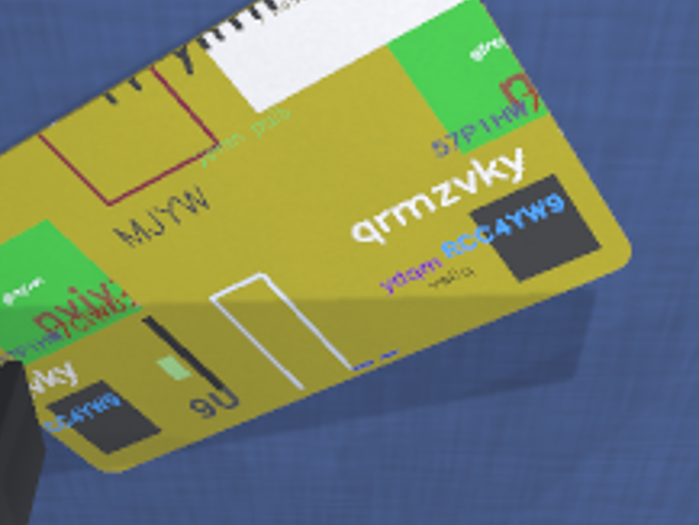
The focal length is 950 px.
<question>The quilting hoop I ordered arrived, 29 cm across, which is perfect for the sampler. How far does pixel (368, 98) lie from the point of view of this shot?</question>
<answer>10.2 cm.</answer>
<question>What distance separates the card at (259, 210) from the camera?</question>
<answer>11.3 cm.</answer>
